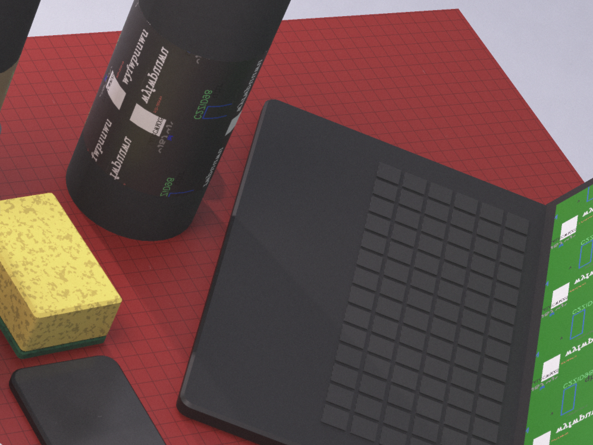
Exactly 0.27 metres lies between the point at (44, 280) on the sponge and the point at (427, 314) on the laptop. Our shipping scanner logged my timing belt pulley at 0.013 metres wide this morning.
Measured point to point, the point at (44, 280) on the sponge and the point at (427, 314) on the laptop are 0.27 metres apart.
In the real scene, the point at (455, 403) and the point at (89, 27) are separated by 1.28 metres, point to point.
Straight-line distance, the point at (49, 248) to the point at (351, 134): 0.3 metres.
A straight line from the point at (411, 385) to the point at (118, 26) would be 1.29 metres long.
